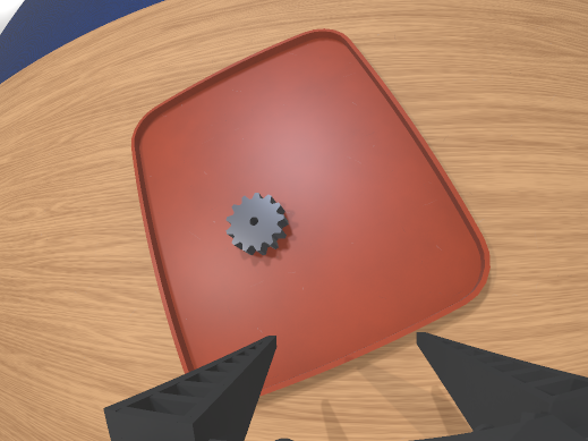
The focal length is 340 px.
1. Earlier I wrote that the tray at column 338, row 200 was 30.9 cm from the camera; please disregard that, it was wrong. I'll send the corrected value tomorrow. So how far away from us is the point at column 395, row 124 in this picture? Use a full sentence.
In camera coordinates, the point at column 395, row 124 has a depth of 25.5 cm.
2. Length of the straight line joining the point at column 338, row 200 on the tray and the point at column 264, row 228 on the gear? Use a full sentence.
The Euclidean distance from the point at column 338, row 200 on the tray to the point at column 264, row 228 on the gear measures 5.7 cm.
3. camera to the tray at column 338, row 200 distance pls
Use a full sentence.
The tray at column 338, row 200 sits 24.6 cm from the camera.
